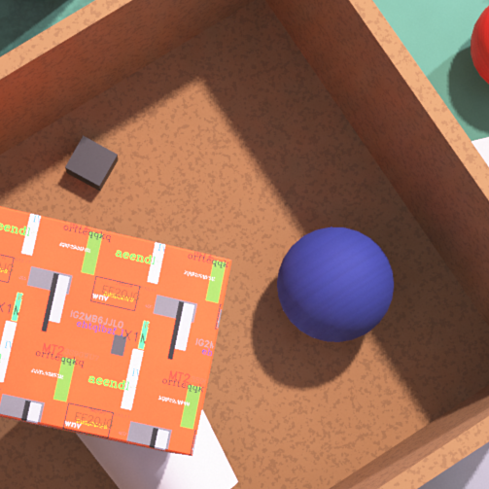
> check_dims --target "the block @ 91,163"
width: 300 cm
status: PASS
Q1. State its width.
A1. I think there's been a mix-up: it looks like 2.6 cm, not 300 cm.

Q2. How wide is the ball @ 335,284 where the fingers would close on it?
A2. It's about 6.5 cm across.

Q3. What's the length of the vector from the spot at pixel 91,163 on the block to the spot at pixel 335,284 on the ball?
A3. About 16.8 cm apart.

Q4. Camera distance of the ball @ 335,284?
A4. Approximately 62.9 cm.

